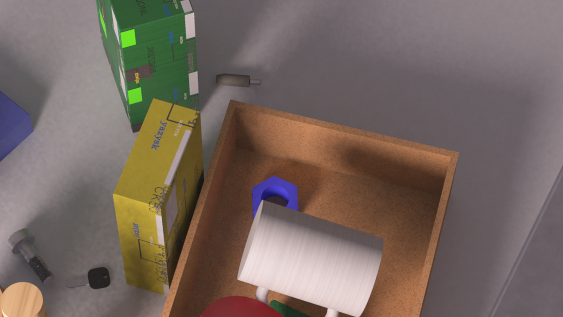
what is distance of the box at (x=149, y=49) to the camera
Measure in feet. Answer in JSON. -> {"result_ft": 4.9}
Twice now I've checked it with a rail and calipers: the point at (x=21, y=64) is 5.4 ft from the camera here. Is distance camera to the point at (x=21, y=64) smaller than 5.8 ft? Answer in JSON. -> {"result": true}
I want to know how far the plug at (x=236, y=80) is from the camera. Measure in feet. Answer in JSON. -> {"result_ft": 5.3}
